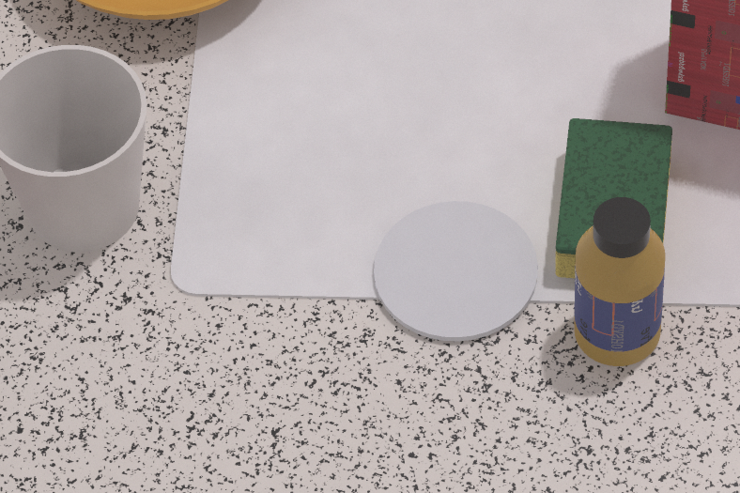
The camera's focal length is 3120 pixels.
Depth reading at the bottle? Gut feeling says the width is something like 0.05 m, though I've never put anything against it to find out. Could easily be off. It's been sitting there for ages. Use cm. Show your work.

Actual size ≈ 4.7 cm
Opposite edges: (575, 279), (663, 283)
Size in pixels = √((663 − 575)² + (283 − 279)²) = 88 px
Distance = focal length × actual size / size in pixels = 3120 × 4.7 / 88 = 166.6 cm
